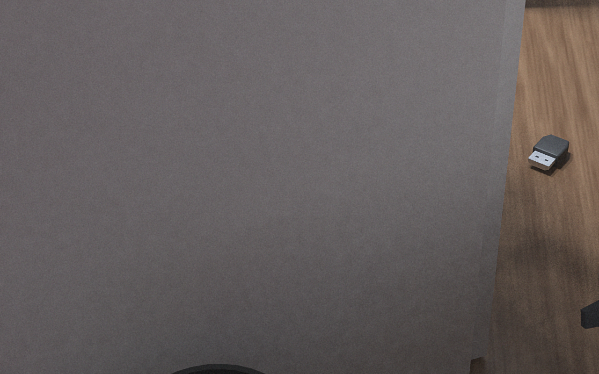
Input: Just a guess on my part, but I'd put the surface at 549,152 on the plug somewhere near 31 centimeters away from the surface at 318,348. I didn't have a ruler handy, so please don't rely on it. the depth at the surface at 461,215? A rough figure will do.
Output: 59 centimeters.
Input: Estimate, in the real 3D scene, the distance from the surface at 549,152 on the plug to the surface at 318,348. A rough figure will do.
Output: 25 centimeters.
